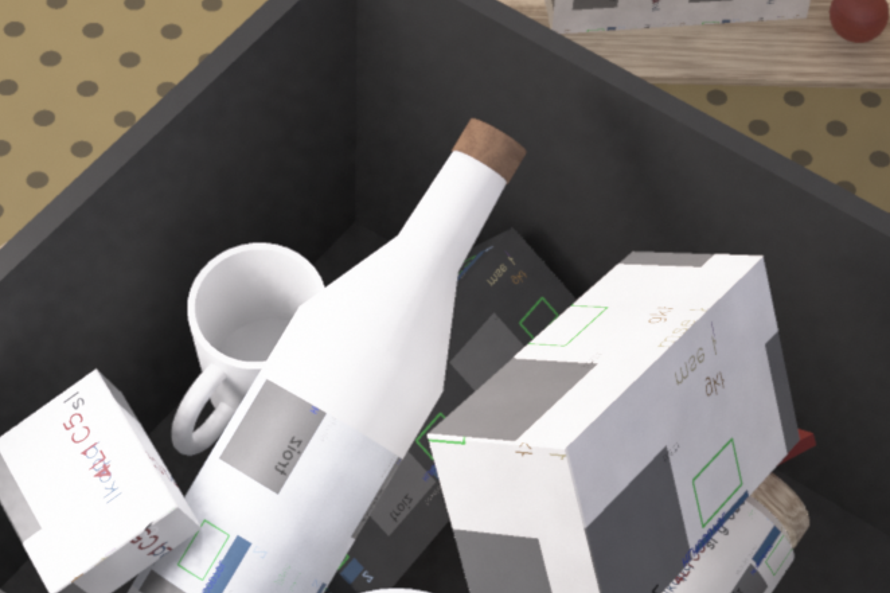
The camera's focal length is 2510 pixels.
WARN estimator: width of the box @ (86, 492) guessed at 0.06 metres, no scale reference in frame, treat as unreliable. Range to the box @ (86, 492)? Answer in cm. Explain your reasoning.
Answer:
Actual size ≈ 7.0 cm
Endpoints: (17, 534), (155, 452)
Size in pixels = √((155 - 17)² + (534 - 452)²) = 161 px
Depth = focal length × actual size / size in pixels = 2510 × 7.0 / 161 = 109.1 cm
